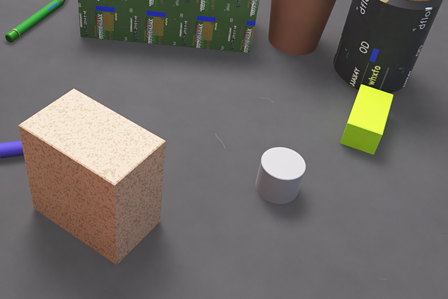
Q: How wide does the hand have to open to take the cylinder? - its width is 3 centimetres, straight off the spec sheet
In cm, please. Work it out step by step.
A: Physical span ≈ 3.0 cm (given)
No estimate is needed, so the answer is 3.0 cm.
